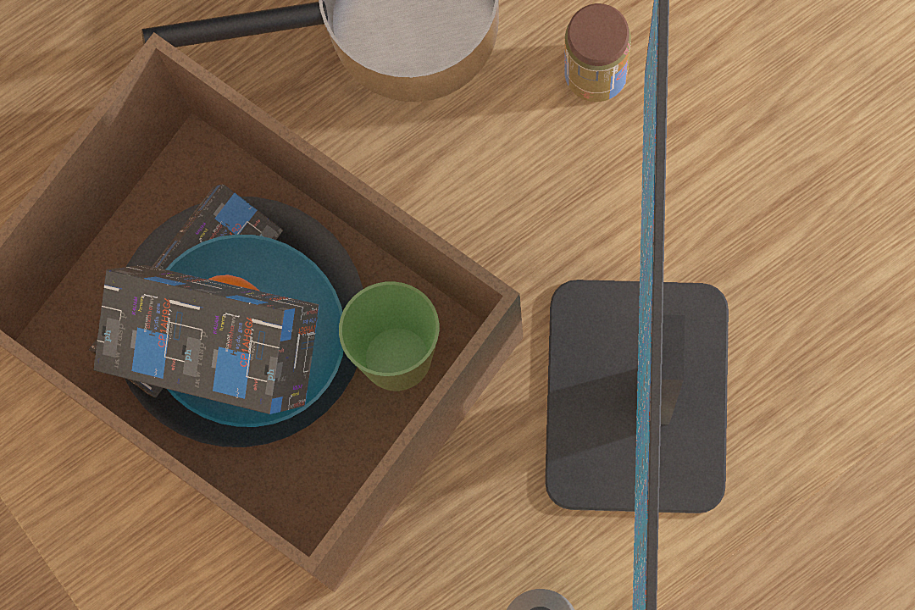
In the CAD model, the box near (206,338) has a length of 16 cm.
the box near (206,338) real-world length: 16 cm
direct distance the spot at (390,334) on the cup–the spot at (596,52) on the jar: 27 cm
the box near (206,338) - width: 8 cm
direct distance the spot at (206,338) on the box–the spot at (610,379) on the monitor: 36 cm
